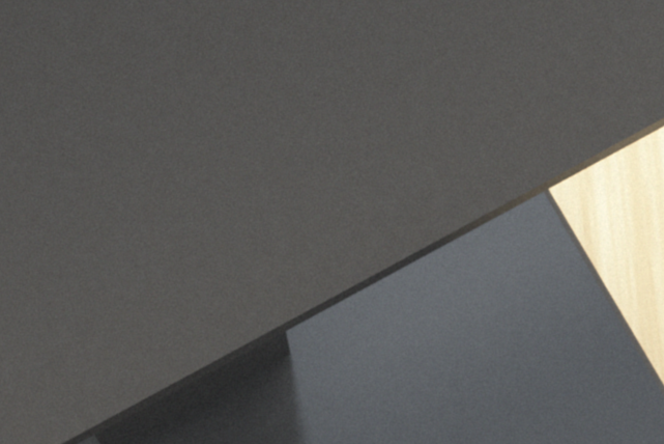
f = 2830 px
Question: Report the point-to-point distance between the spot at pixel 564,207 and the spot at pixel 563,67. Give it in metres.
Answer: 0.183

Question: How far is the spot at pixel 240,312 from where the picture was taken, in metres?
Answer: 0.636

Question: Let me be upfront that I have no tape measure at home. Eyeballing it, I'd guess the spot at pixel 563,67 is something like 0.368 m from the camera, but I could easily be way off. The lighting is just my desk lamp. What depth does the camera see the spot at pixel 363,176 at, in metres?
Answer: 0.585

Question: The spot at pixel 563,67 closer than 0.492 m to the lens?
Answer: no

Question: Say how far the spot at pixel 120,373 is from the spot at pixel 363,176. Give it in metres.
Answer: 0.082

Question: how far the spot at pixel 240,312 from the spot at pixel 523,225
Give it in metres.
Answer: 0.141

